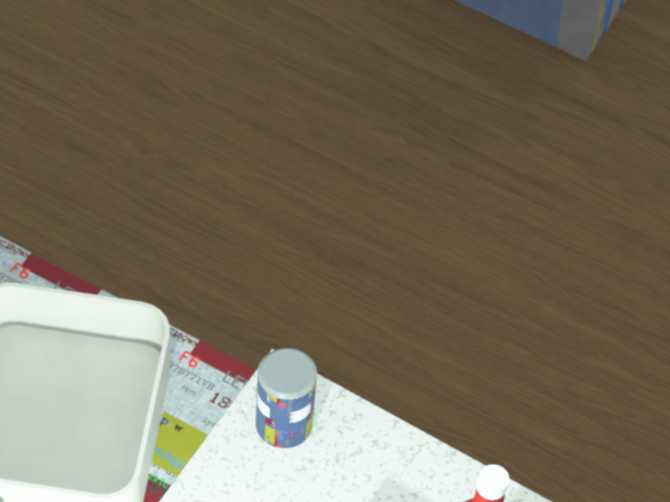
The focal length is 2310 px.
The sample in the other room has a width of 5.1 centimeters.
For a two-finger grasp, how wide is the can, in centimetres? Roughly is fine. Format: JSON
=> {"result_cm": 6}
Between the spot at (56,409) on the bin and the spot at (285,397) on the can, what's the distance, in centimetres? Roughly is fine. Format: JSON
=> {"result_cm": 29}
